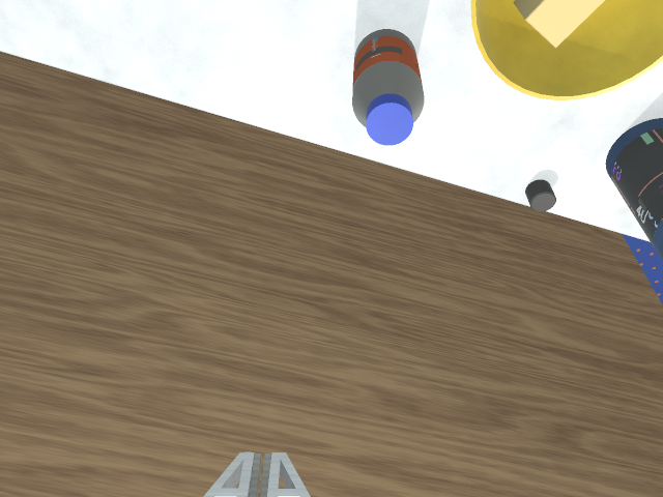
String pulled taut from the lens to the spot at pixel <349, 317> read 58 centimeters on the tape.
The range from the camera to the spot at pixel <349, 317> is 58 centimeters.
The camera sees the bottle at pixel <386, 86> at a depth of 25 centimeters.
